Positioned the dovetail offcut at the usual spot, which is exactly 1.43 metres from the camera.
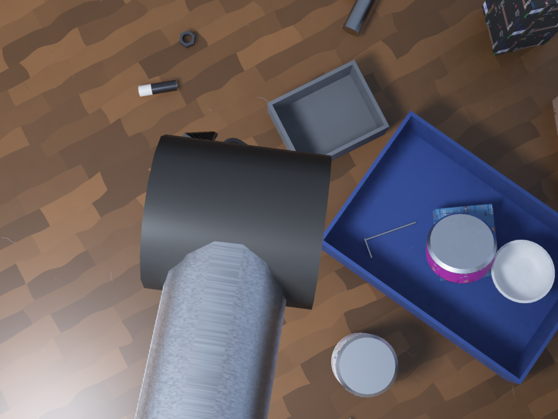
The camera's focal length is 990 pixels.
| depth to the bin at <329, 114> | 1.3 metres |
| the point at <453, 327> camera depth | 1.27 metres |
